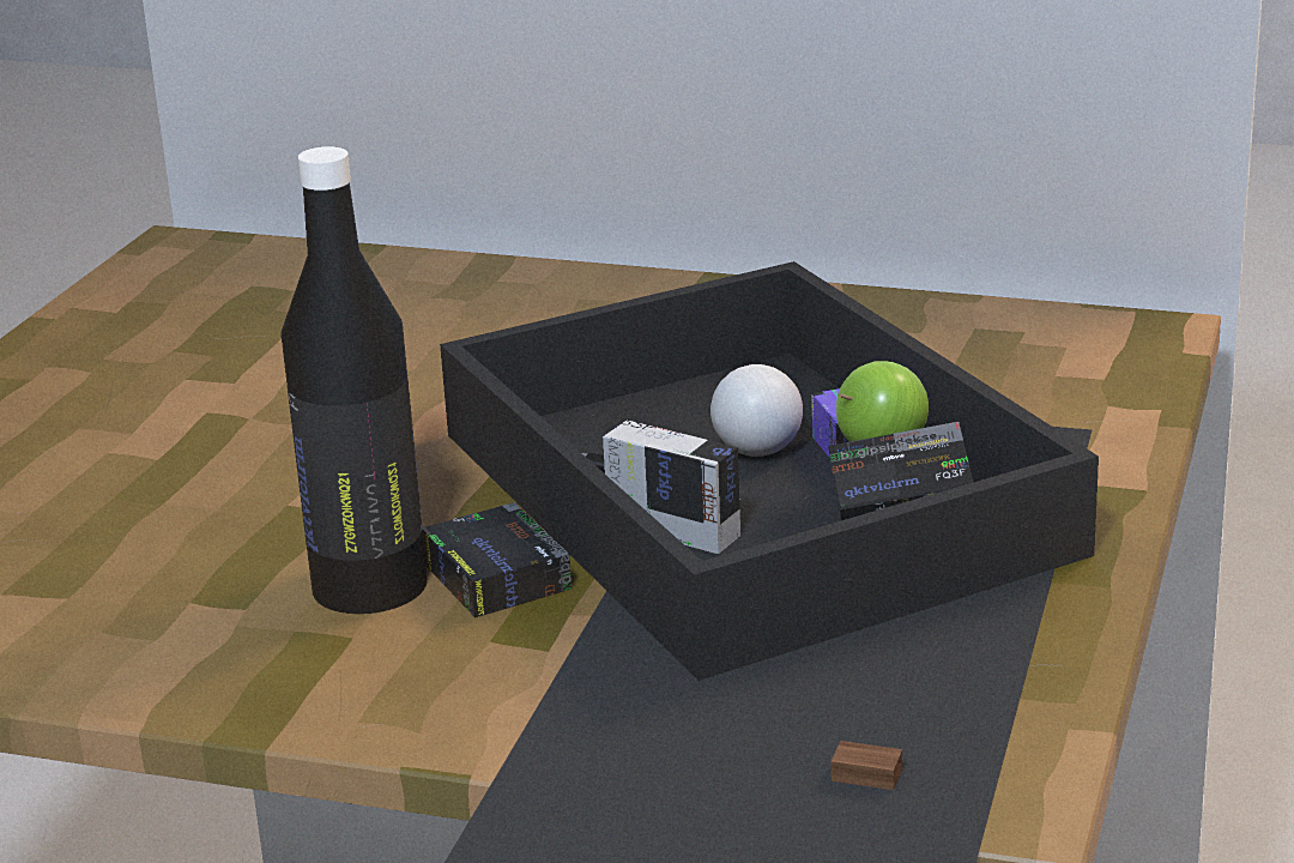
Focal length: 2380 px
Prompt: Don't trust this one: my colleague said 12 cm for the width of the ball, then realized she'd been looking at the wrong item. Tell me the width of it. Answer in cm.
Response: 7

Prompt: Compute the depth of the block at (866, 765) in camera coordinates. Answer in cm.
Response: 136

